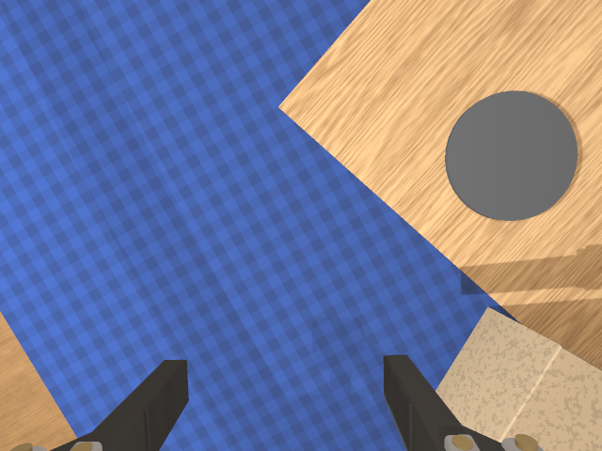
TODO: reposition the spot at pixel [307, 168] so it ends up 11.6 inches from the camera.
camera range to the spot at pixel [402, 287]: 9.5 inches
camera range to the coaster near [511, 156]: 9 inches
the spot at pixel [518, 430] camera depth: 6.8 inches
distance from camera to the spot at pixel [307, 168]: 9.3 inches
